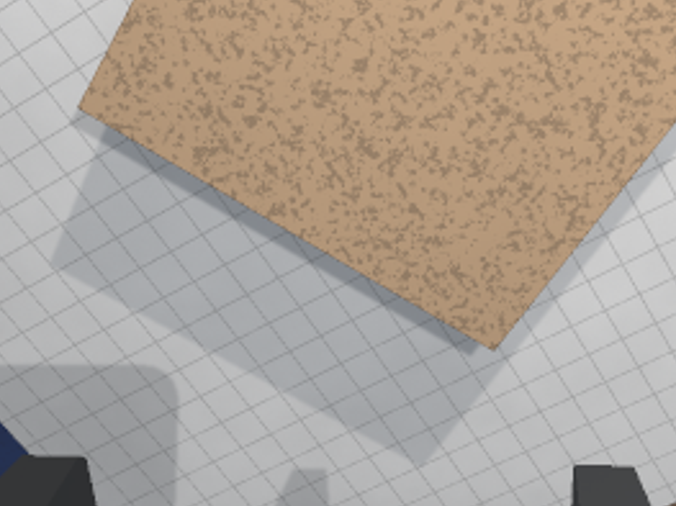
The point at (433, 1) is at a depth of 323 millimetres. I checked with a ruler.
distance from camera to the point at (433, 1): 323 millimetres
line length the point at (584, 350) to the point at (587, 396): 25 millimetres
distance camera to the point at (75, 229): 446 millimetres
